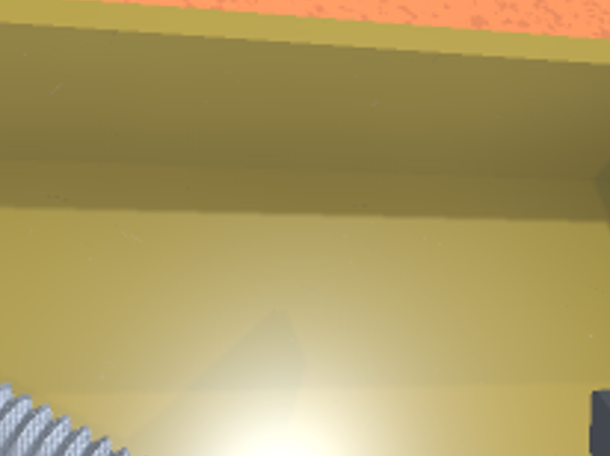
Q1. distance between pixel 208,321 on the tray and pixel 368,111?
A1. about 5.2 centimetres

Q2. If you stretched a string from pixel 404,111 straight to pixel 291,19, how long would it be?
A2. about 3.1 centimetres

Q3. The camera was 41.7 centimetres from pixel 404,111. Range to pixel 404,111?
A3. 41.7 centimetres

